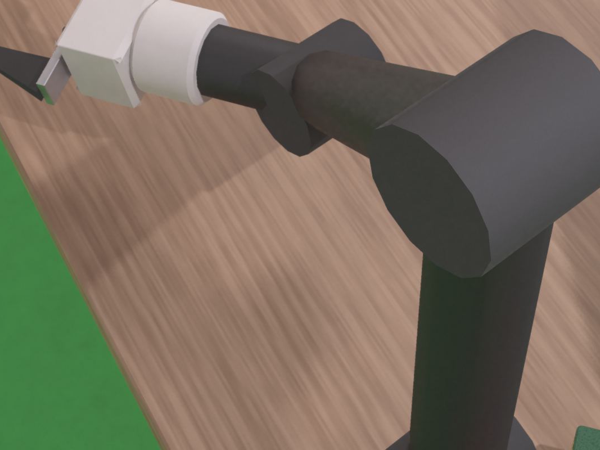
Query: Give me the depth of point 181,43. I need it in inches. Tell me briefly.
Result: 30.4 inches from the camera.
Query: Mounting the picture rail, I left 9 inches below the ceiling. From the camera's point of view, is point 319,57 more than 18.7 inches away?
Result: yes
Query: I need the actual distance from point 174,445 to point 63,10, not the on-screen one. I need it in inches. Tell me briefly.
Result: approx 14.3 inches
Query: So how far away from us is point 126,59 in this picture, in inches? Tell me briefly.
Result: Looks like 30.8 inches.
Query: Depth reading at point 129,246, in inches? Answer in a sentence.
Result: It's roughly 33 inches from the lens.
